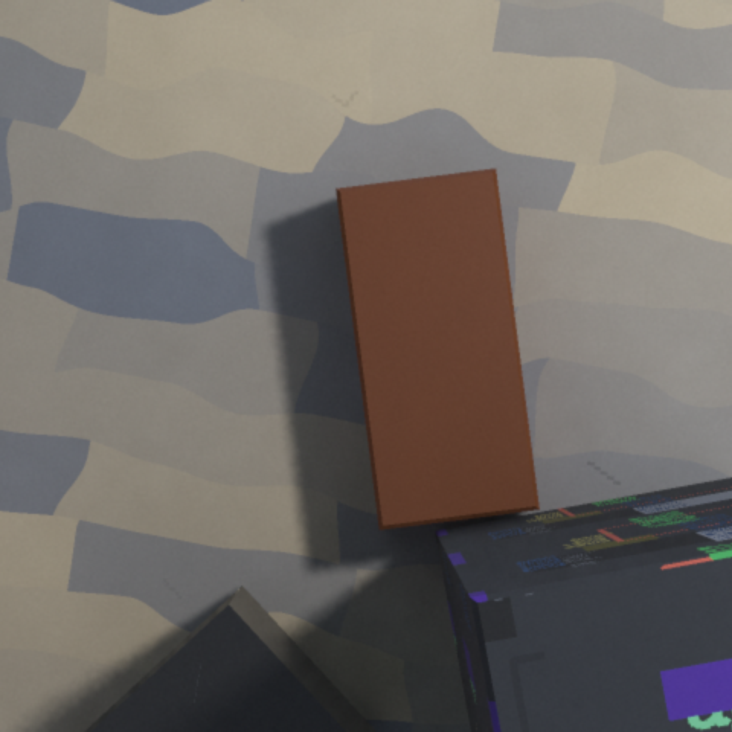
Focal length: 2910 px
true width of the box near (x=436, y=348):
1.2 inches
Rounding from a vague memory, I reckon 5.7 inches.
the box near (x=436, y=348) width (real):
1.2 inches
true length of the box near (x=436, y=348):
2.6 inches
